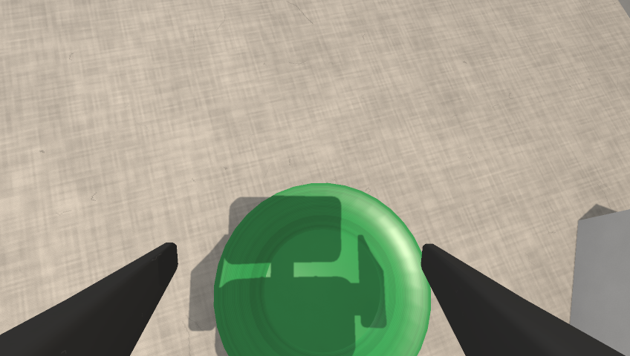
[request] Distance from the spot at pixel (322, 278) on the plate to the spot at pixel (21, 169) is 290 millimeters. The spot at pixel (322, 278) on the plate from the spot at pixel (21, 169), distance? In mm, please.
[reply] 290 millimeters
